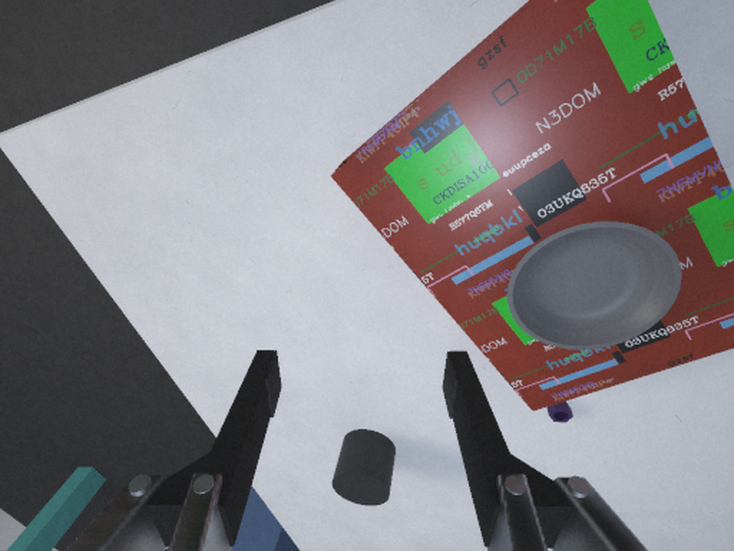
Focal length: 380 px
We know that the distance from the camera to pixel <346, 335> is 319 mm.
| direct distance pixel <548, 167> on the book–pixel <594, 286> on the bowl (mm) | 75 |
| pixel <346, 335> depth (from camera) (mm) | 319 |
